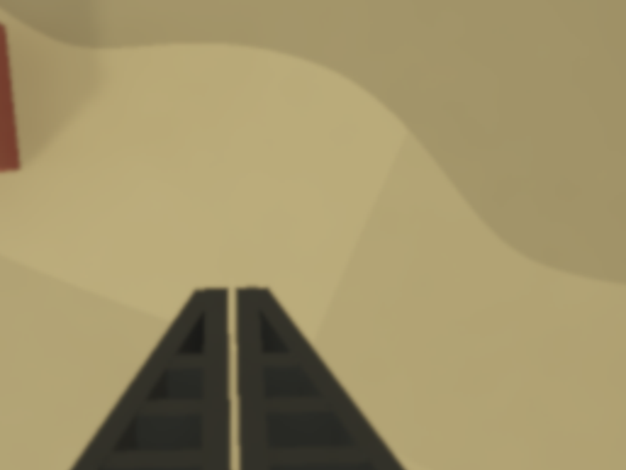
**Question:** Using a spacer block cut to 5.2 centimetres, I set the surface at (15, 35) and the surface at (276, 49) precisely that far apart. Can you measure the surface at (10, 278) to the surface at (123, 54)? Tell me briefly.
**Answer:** Straight line: 4.9 centimetres.

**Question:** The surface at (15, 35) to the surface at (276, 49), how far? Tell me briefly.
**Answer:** Straight line: 5.2 centimetres.

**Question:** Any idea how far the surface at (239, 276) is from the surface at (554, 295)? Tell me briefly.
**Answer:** It comes to 6 centimetres.

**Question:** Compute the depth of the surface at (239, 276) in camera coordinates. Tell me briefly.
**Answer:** 28 centimetres.

